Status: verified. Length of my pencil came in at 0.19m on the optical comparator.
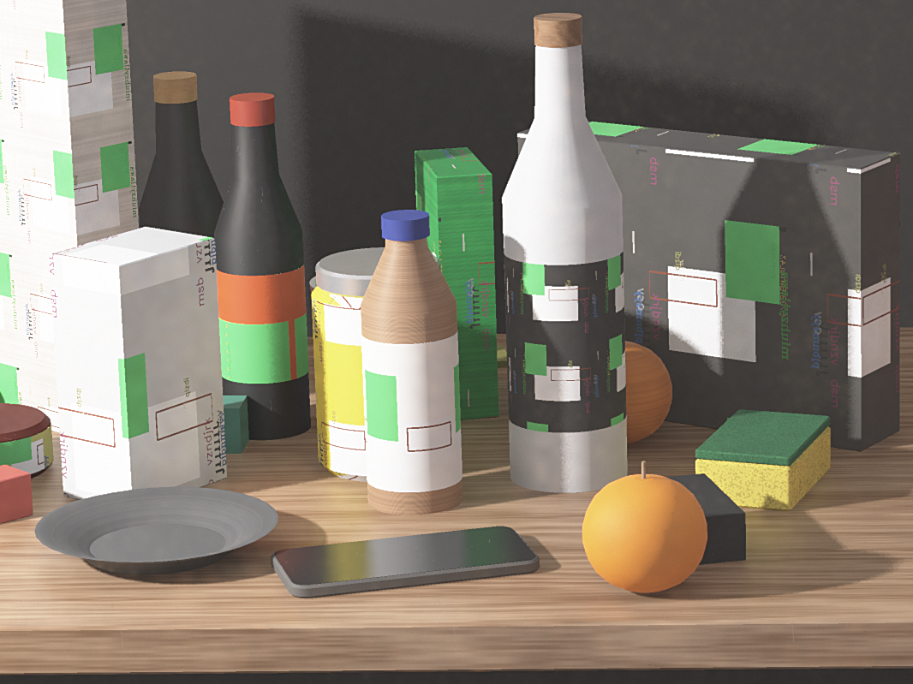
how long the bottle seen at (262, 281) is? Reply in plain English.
The span of the bottle seen at (262, 281) along its longest direction is 0.24m.
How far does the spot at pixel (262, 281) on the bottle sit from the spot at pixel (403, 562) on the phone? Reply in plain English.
The Euclidean distance from the spot at pixel (403, 562) on the phone to the spot at pixel (262, 281) on the bottle measures 0.32m.
